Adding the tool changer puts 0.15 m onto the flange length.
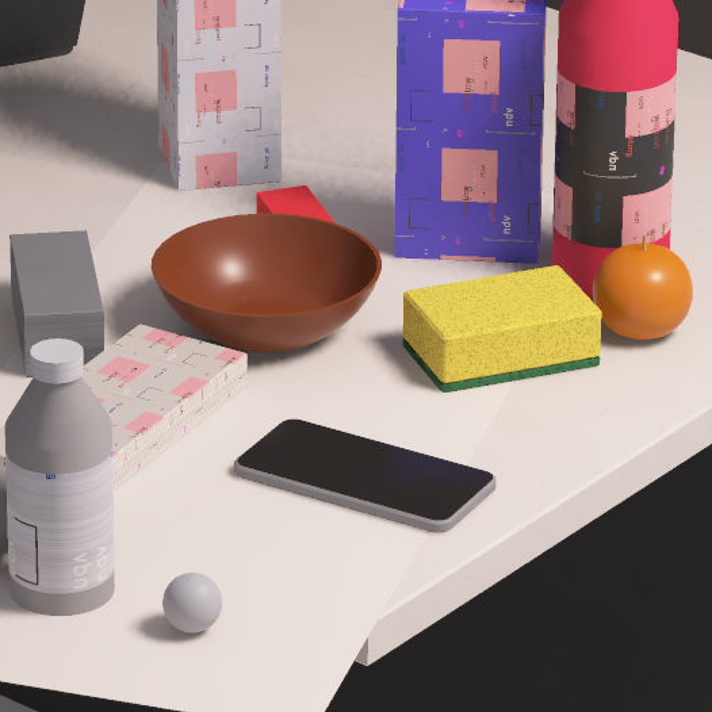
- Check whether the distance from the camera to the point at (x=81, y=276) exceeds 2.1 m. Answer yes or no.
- yes
